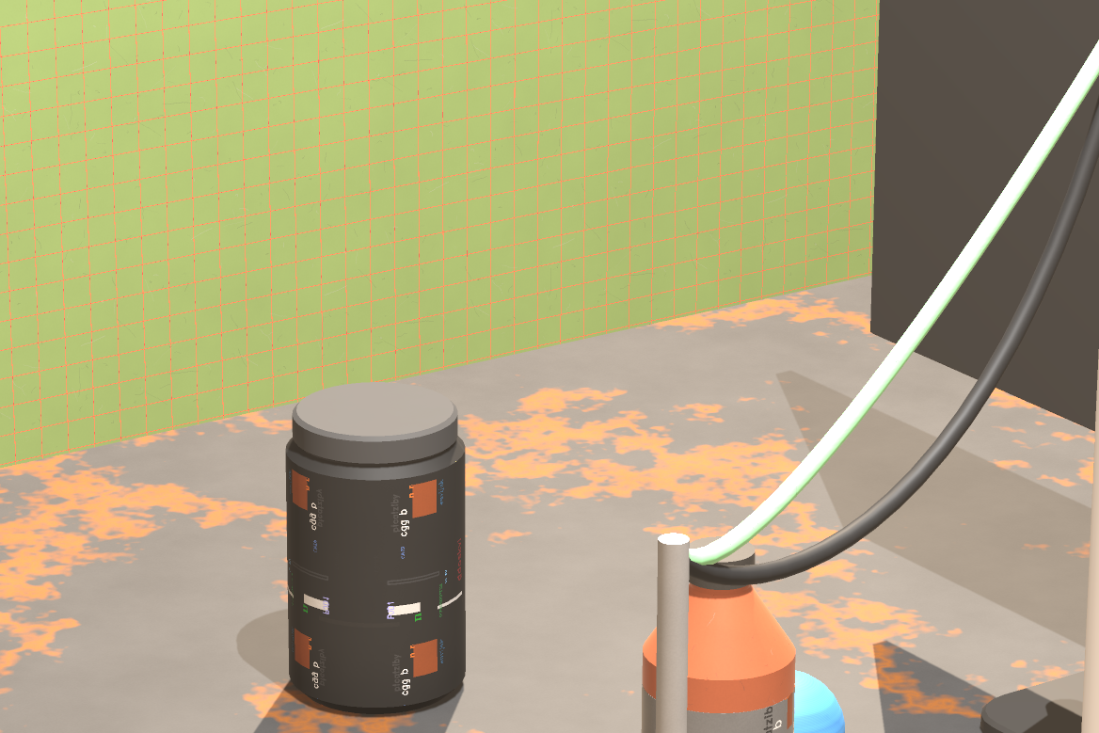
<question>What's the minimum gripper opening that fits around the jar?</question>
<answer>0.08m</answer>
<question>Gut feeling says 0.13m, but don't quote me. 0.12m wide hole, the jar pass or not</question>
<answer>Yes</answer>
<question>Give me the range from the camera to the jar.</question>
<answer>2.24m</answer>
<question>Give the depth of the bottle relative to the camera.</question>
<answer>2.04m</answer>
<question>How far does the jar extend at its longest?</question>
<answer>0.16m</answer>
